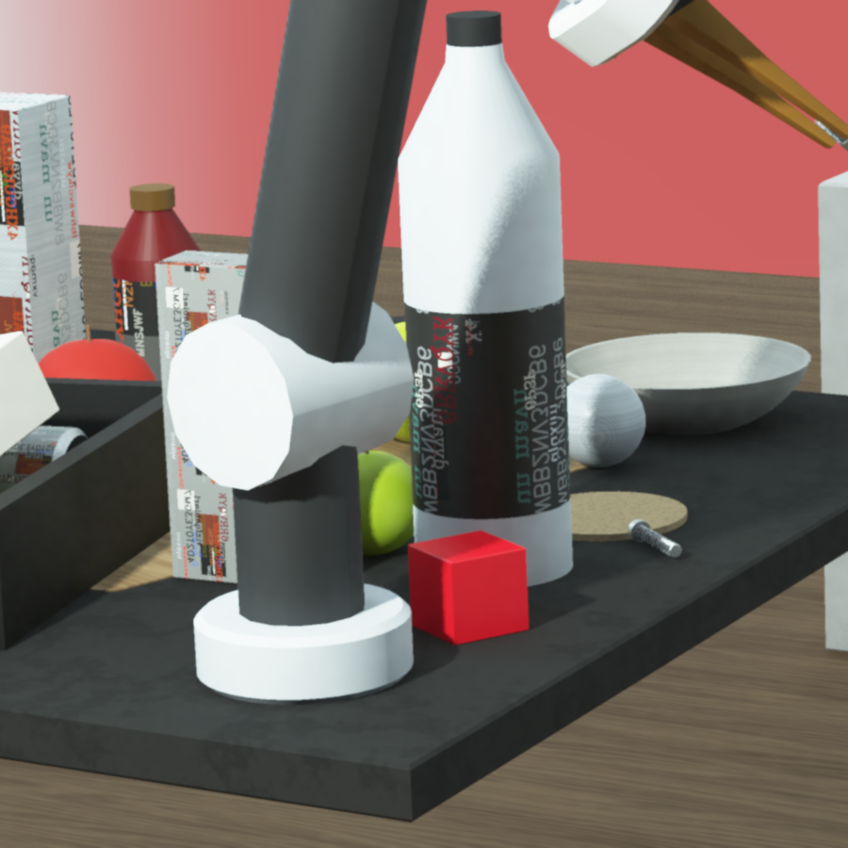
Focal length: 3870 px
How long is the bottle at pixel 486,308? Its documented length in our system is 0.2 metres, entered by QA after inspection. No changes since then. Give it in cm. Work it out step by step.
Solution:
True span ~ 20.0 cm (from the question)
No estimate is needed, so the answer is 20.0 cm.
